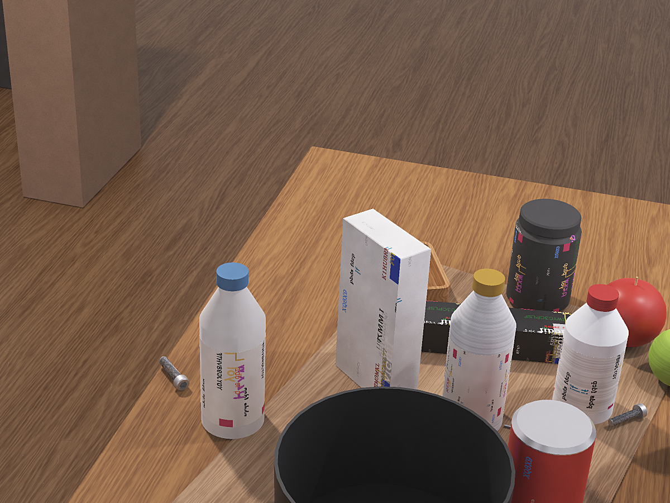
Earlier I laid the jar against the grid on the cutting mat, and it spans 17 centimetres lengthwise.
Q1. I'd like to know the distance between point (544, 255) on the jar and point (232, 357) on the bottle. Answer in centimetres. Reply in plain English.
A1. Straight line: 54.1 centimetres.

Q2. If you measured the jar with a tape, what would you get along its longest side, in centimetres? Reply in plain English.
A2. No need to estimate: it's 17 centimetres.

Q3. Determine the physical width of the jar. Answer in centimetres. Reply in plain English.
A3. 9.8 centimetres

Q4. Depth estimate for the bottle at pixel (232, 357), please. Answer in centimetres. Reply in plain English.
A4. That's 150.6 centimetres.

